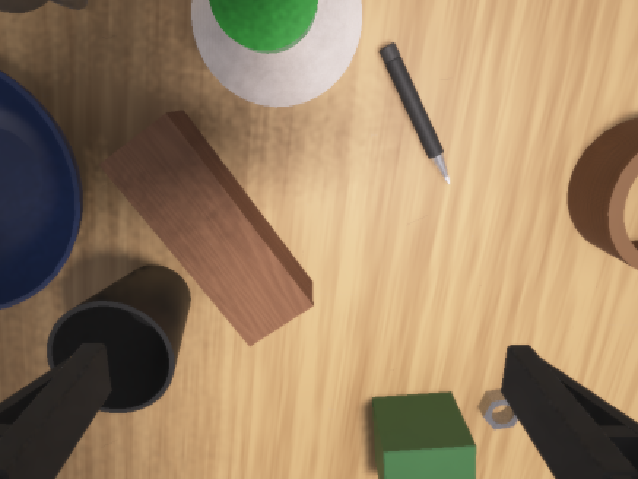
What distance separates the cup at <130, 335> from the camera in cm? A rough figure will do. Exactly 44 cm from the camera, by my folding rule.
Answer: 44 cm
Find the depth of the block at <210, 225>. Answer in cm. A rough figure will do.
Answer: 38 cm
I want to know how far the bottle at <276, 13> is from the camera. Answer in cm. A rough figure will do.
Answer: 17 cm
